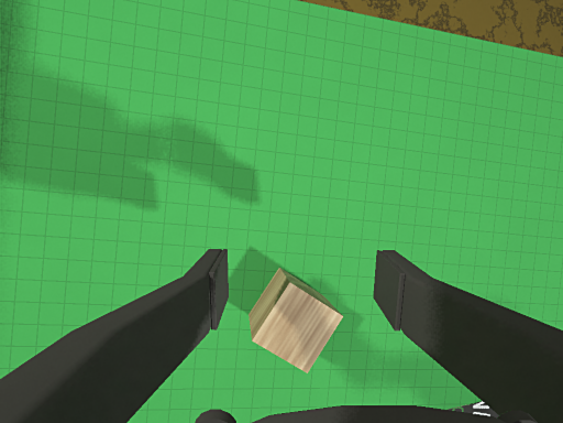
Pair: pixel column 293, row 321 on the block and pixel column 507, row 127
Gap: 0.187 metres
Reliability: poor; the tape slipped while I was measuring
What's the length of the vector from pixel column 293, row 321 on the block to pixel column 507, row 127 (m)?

0.243 metres

